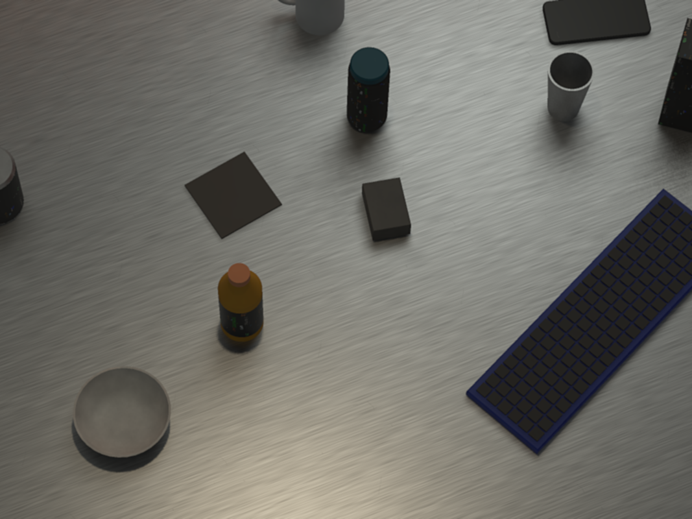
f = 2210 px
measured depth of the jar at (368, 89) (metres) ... 3.14
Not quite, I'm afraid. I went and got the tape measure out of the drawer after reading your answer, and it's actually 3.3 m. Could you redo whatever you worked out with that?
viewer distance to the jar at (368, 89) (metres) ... 3.3
